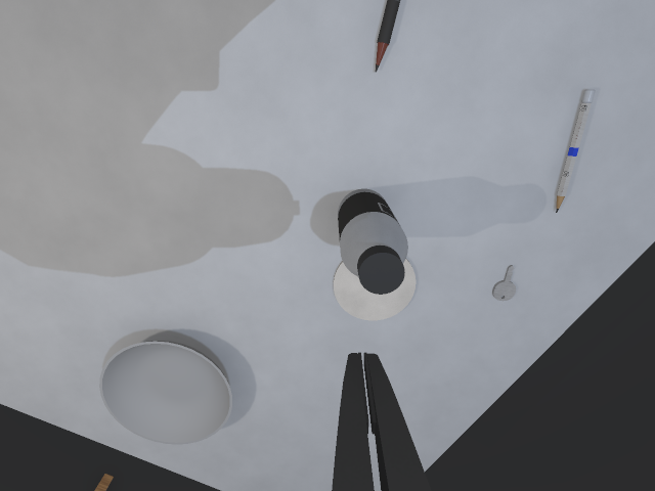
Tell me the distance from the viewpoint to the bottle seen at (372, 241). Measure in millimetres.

245 millimetres

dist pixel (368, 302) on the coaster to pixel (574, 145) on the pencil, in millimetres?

248 millimetres

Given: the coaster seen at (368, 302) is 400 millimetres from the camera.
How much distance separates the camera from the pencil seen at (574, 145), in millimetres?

334 millimetres

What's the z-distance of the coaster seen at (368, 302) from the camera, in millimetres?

400 millimetres

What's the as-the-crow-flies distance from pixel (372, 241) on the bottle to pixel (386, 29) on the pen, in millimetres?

186 millimetres

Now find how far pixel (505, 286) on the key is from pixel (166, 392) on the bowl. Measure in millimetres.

425 millimetres

